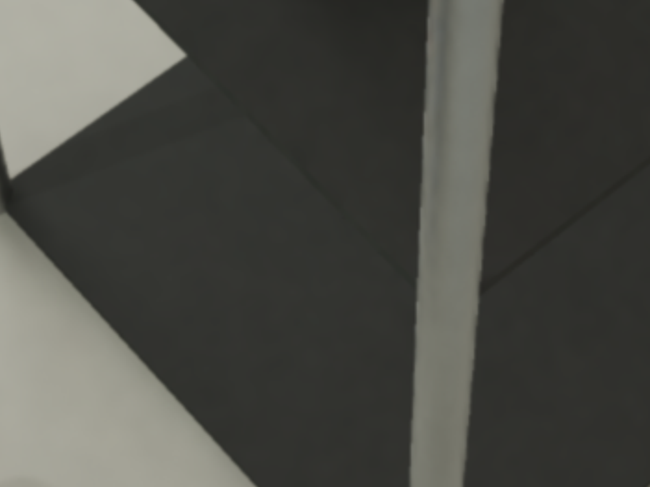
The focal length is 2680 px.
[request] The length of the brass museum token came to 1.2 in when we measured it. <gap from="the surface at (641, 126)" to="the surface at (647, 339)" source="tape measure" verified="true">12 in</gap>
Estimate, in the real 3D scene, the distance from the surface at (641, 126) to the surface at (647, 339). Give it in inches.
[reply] 12 in
